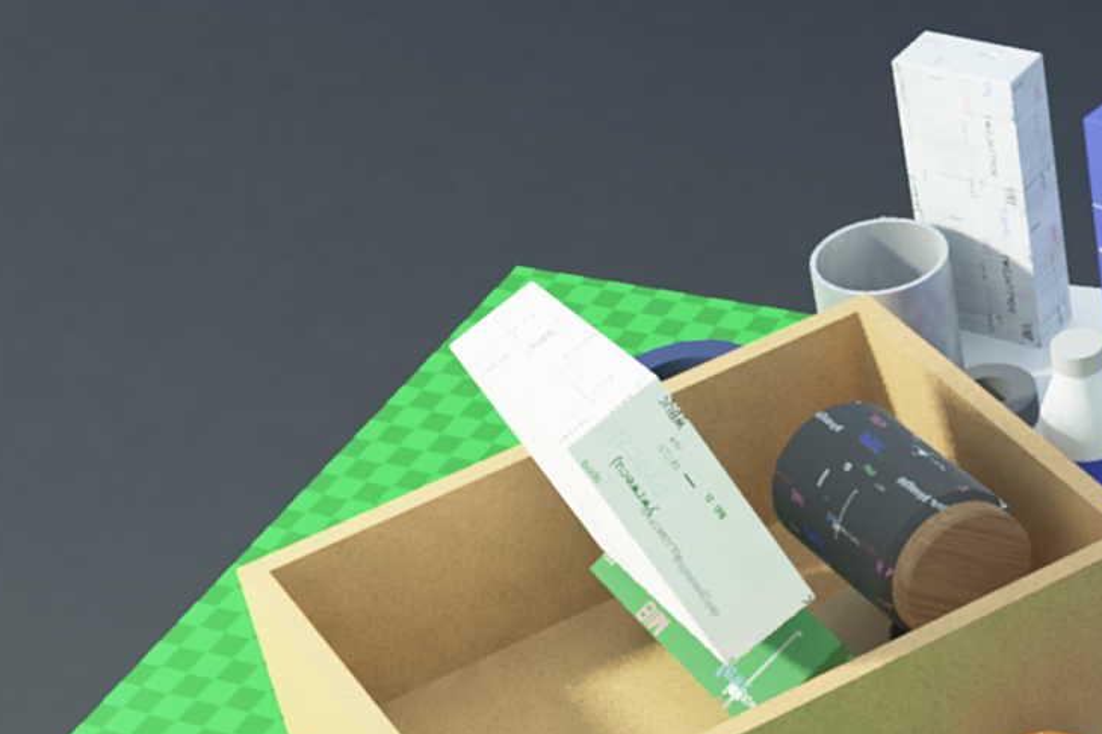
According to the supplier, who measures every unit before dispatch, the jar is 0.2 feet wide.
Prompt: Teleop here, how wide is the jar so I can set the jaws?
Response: 0.2 feet wide.

